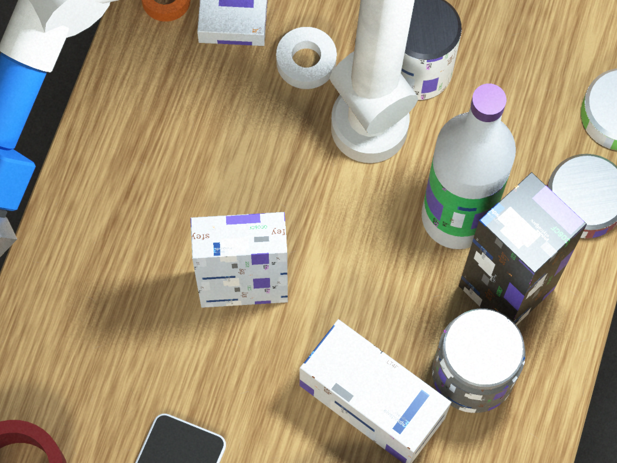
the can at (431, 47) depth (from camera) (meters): 1.68
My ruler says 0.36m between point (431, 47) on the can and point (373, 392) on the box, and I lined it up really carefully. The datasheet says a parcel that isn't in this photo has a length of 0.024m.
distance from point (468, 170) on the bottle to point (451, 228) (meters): 0.15
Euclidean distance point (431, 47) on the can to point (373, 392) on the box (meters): 0.36
